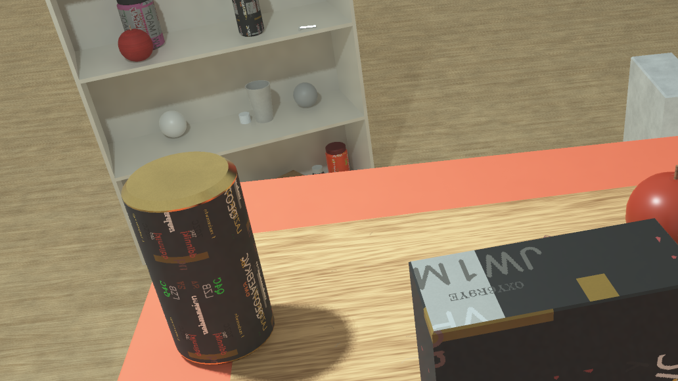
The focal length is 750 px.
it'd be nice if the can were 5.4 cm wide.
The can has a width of 6.3 cm.
